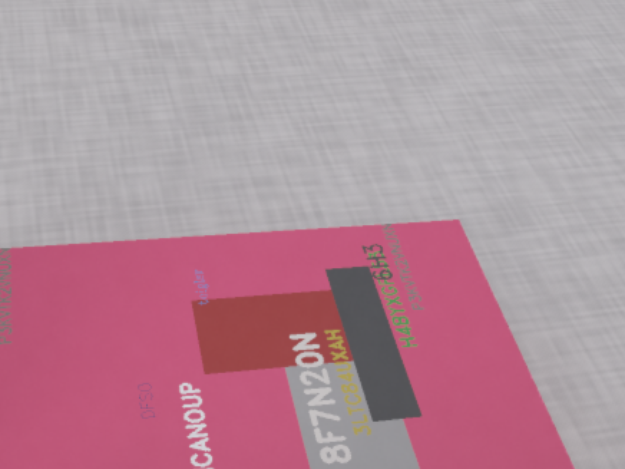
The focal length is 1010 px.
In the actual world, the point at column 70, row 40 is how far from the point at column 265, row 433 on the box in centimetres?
18.8
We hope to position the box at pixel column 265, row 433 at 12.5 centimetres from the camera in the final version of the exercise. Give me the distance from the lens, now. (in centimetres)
17.8
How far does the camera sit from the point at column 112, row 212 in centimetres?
26.6
